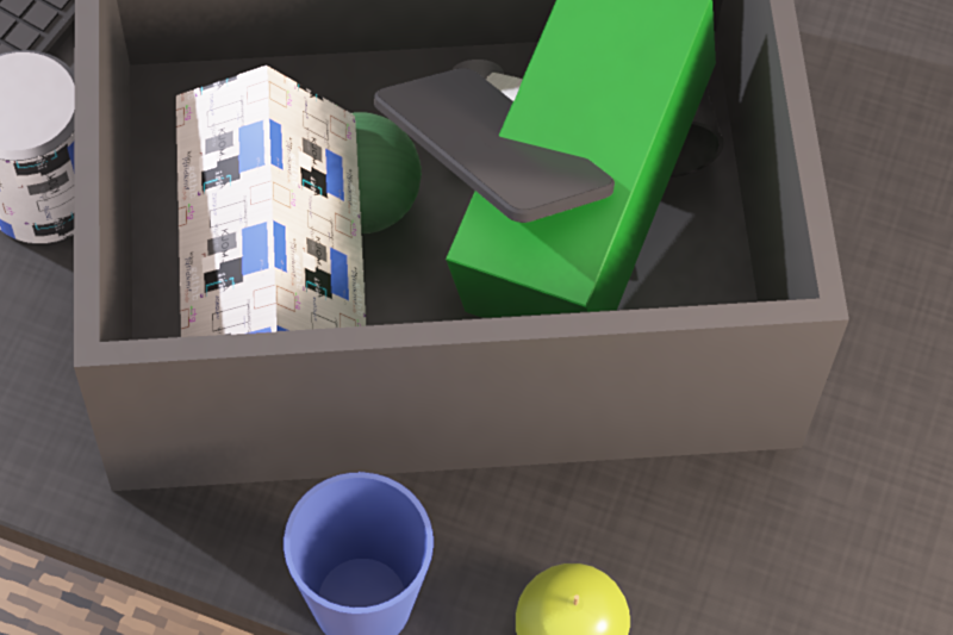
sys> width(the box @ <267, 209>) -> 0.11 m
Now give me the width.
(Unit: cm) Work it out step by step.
Physical size ≈ 11.0 cm (your figure)
There's nothing to calculate: the width is 11.0 cm.
